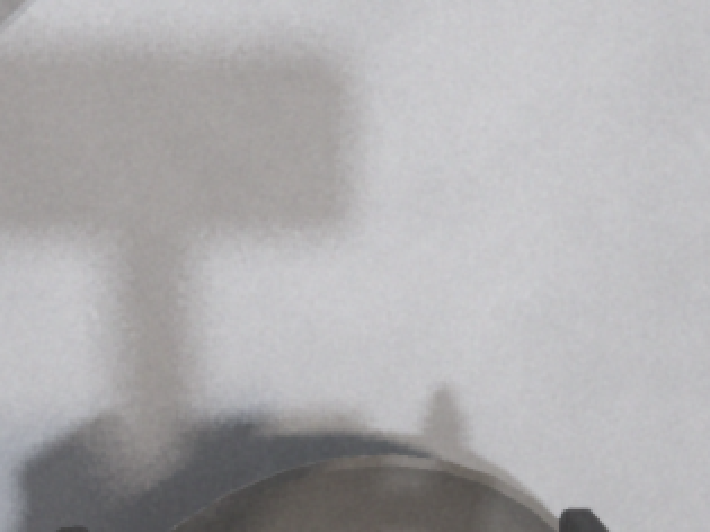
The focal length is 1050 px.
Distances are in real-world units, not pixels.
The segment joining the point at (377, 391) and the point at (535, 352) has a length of 5 cm.
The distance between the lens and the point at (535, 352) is 34 cm.
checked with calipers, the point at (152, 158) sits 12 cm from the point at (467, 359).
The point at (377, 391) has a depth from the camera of 34 cm.
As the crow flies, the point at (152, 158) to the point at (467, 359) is 12 cm.
